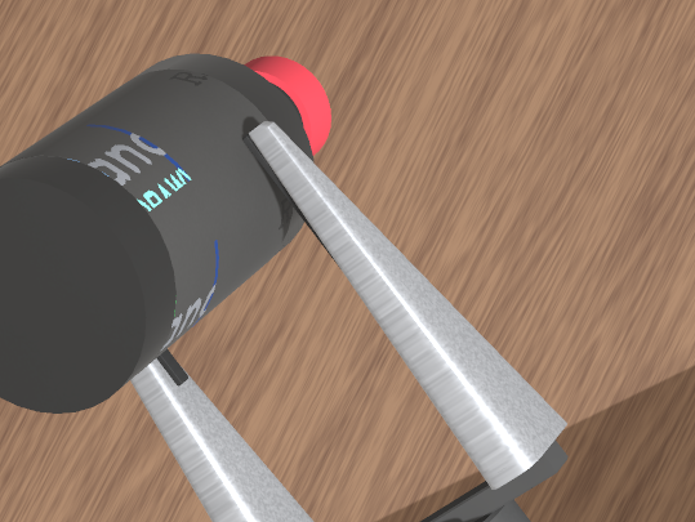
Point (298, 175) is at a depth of 0.674m.
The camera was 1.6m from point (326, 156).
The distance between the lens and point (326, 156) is 1.6m.
